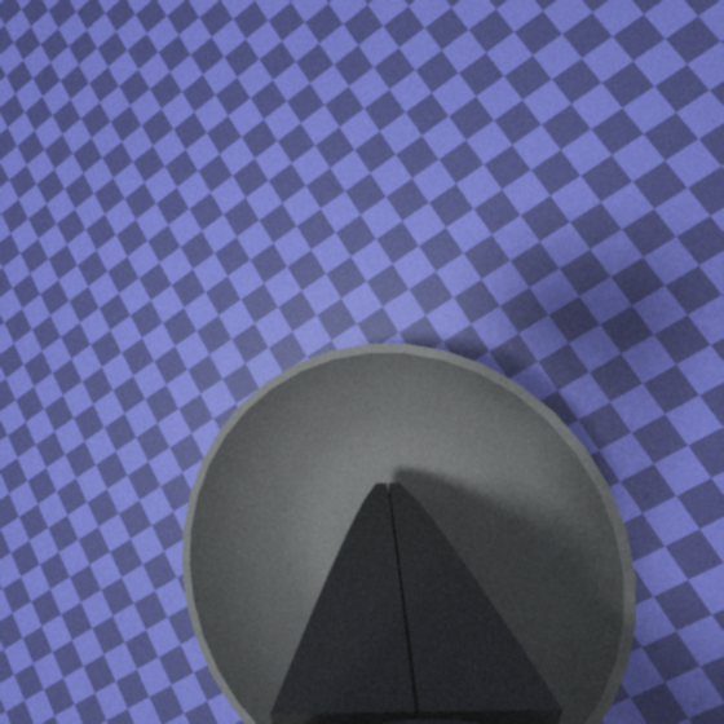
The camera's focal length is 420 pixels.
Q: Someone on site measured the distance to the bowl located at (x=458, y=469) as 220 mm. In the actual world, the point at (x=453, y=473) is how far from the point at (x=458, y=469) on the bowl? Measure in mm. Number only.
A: 3
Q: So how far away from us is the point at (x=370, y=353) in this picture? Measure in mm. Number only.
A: 187
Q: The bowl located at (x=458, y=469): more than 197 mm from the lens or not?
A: yes
